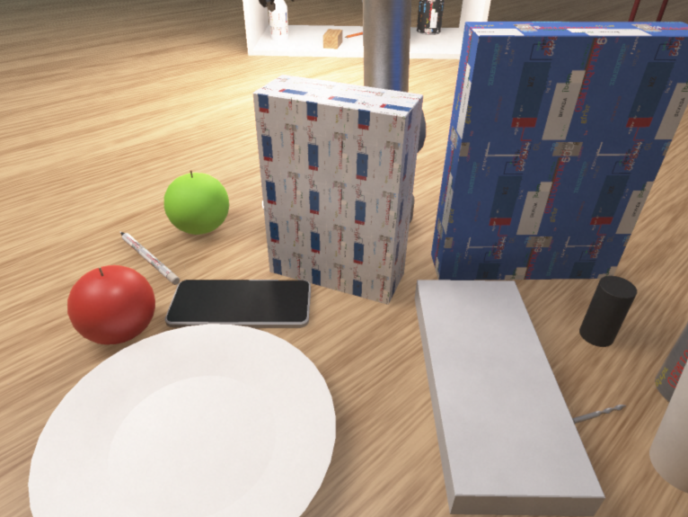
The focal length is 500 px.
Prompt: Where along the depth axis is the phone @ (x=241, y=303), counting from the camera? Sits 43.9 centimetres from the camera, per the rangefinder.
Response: Depth: 43.9 centimetres.

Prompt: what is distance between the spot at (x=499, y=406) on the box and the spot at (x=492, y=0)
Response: I get 160.6 centimetres.

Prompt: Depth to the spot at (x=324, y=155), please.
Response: That's 38.7 centimetres.

